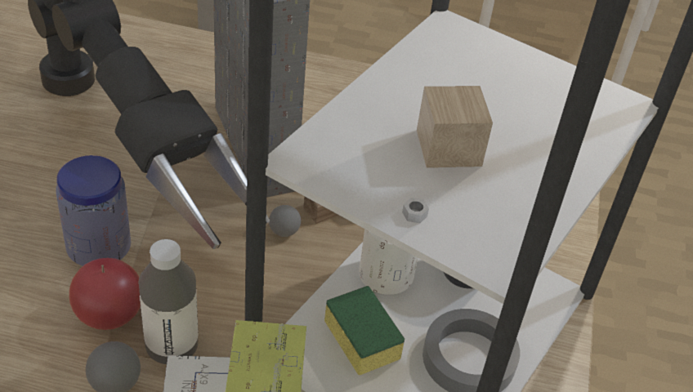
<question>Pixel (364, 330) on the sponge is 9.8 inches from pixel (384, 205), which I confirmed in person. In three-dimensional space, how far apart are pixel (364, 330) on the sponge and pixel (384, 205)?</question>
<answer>9.8 inches</answer>
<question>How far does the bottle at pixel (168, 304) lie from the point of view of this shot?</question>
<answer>37.3 inches</answer>
